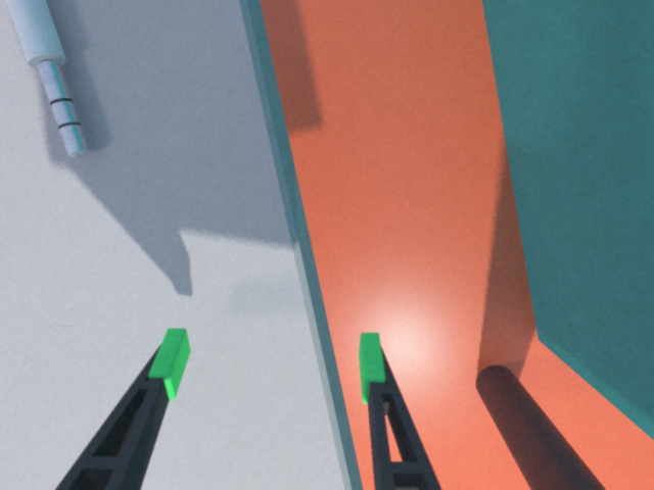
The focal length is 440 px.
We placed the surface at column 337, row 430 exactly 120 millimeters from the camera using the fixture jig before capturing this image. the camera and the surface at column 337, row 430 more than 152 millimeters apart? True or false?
False
